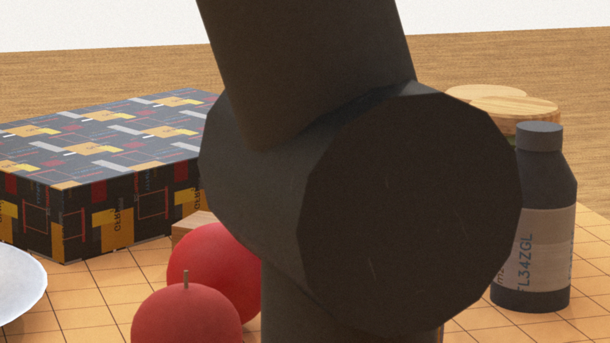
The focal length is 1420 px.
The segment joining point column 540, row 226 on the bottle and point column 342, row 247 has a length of 15 in.
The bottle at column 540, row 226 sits 36 in from the camera.
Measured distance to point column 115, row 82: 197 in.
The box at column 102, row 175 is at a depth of 40 in.
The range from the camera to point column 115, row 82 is 197 in.
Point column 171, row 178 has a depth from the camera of 42 in.
